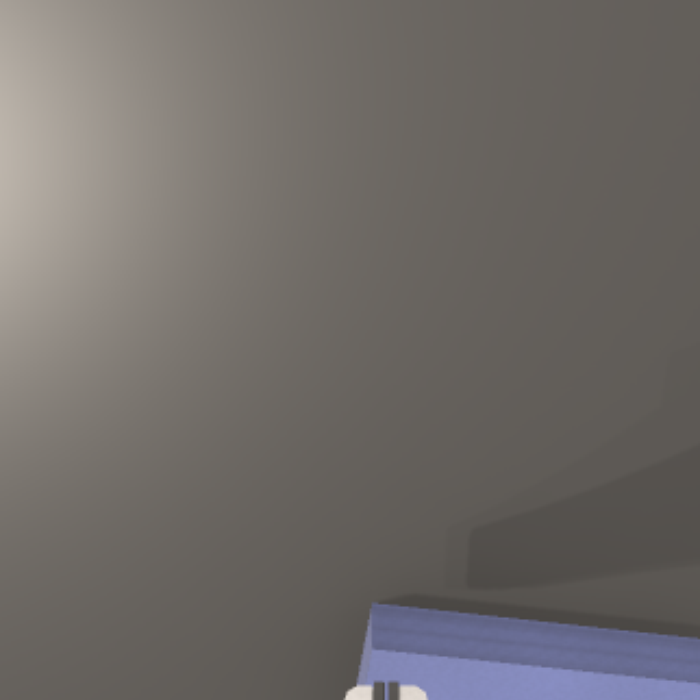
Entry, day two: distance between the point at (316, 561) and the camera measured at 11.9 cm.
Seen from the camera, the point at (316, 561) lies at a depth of 11.9 cm.
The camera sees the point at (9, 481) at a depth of 11.5 cm.
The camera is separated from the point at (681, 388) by 10.7 cm.
